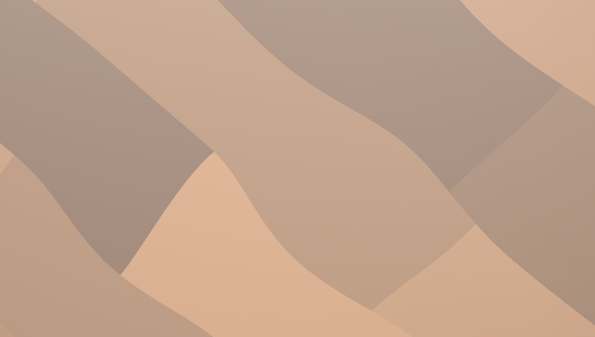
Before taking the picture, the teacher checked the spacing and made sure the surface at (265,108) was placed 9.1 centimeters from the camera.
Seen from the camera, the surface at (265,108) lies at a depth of 9.1 centimeters.
